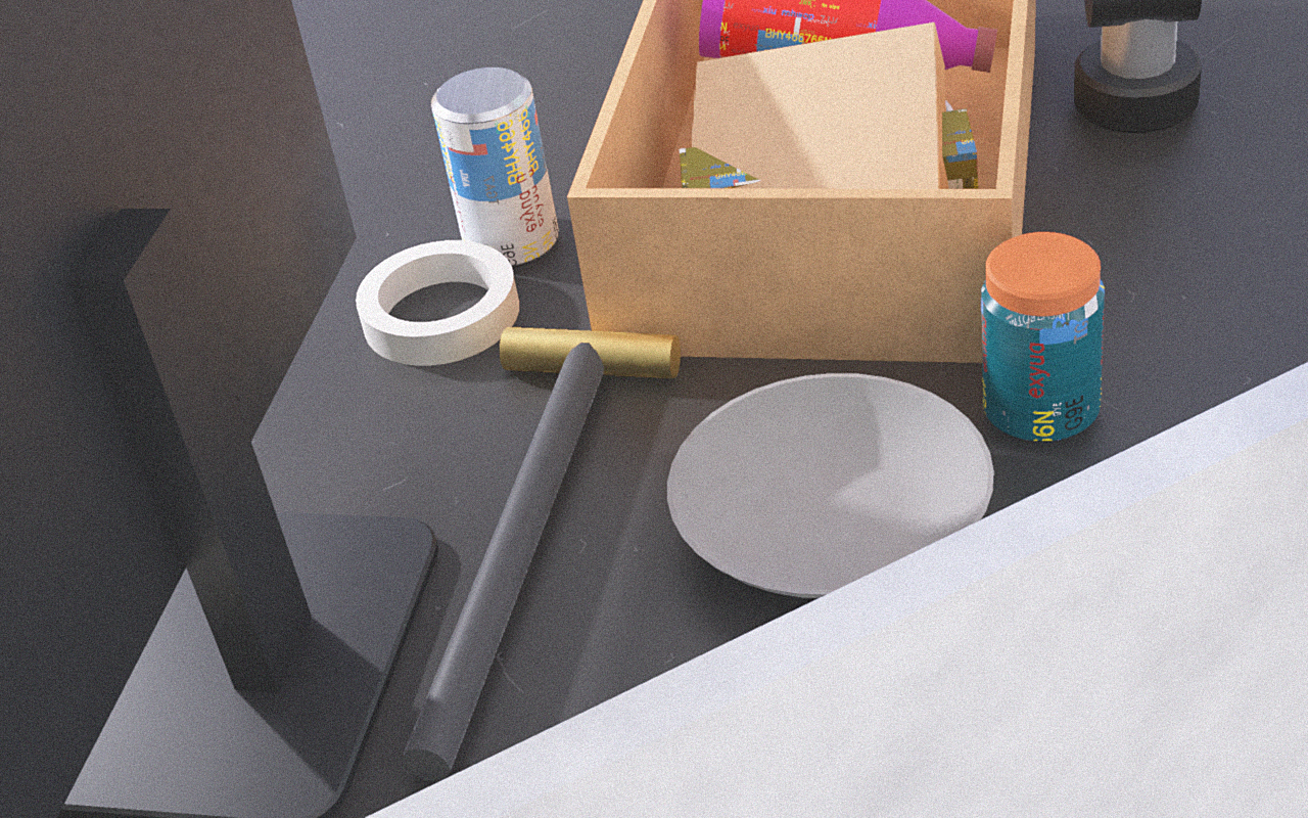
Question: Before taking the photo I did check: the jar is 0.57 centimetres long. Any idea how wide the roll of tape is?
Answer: approx. 10.1 centimetres

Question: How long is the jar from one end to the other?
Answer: I think there's been a mix-up: it looks like 11.8 centimetres, not 0.57 centimetres.

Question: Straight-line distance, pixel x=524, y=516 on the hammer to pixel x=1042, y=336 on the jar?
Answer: approx. 30.2 centimetres

